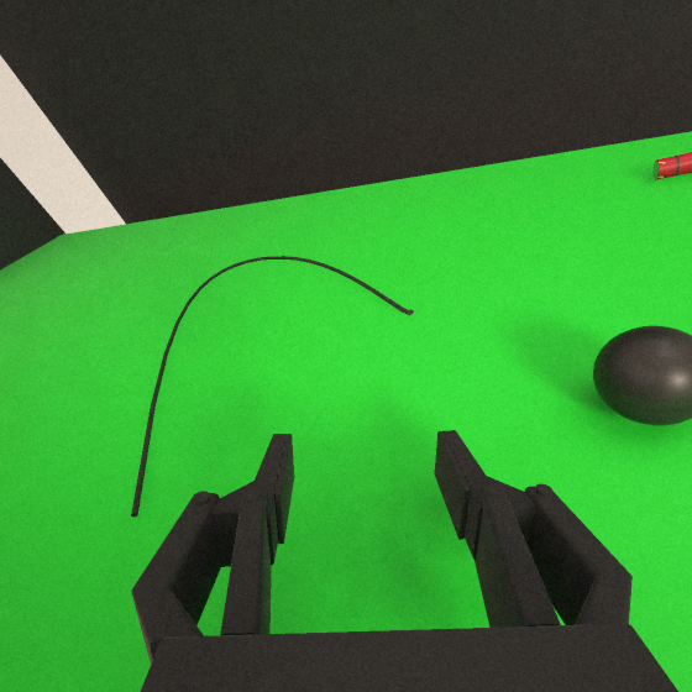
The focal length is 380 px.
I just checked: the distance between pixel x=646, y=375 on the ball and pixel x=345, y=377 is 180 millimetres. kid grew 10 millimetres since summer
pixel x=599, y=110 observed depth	585 millimetres
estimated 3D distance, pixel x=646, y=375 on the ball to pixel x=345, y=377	180 millimetres
